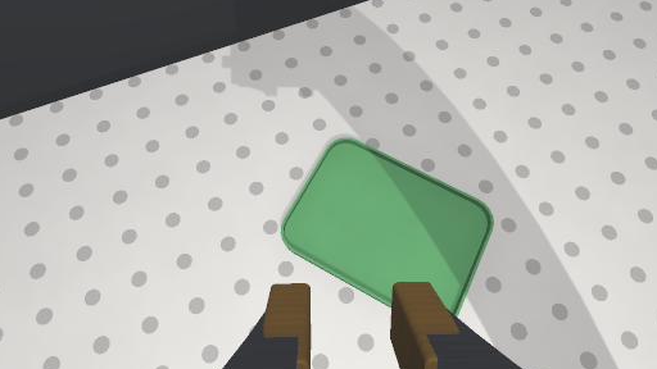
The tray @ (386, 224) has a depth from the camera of 40 centimeters.
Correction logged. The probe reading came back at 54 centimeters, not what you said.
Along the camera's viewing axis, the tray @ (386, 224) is 54 centimeters out.
